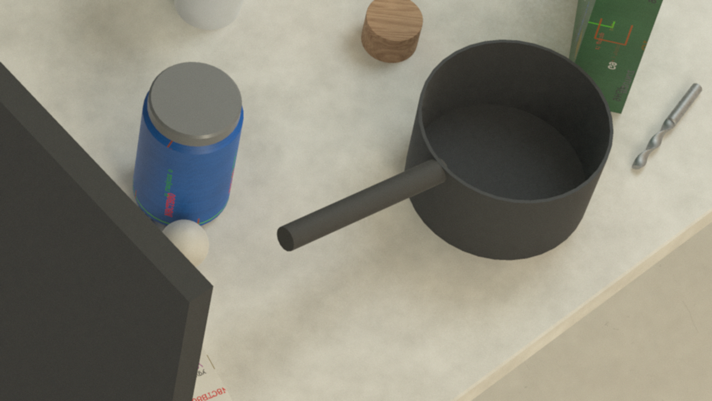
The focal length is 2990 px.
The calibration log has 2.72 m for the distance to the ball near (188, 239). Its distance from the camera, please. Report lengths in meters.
2.72 m

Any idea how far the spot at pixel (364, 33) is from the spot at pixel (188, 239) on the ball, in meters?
0.32 m

